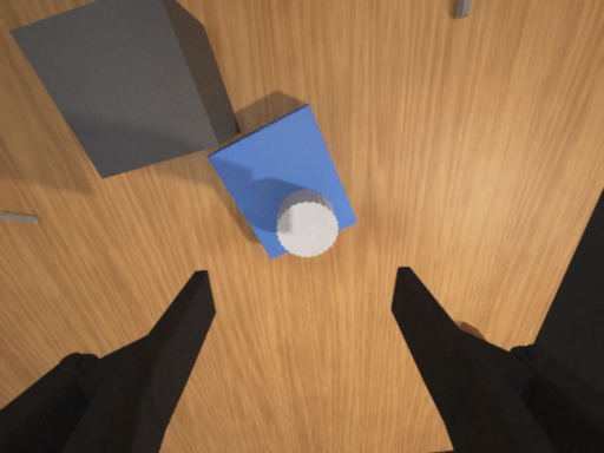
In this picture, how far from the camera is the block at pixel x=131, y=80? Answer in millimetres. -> 103
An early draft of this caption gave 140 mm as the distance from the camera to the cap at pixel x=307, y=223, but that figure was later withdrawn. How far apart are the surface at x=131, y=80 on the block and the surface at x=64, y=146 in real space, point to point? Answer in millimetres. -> 108
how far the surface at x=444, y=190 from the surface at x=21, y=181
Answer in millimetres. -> 300
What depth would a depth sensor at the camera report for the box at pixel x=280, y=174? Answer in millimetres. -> 161
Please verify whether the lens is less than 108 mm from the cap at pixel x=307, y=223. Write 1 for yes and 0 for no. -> 0
